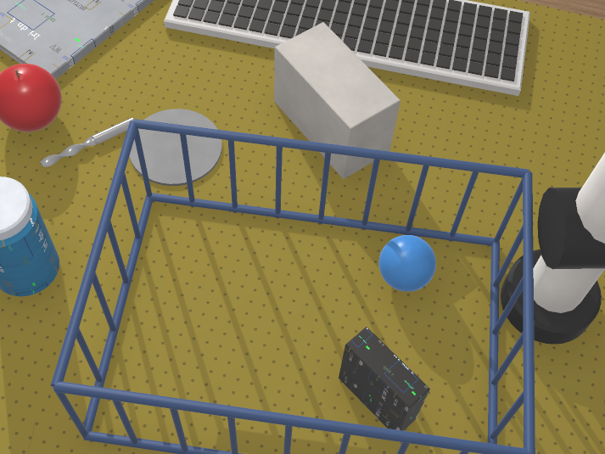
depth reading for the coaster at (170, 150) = 0.938 metres
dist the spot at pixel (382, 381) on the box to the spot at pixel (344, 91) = 0.313 metres
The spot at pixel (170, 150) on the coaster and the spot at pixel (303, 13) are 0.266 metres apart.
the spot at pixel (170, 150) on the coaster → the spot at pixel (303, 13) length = 0.266 metres
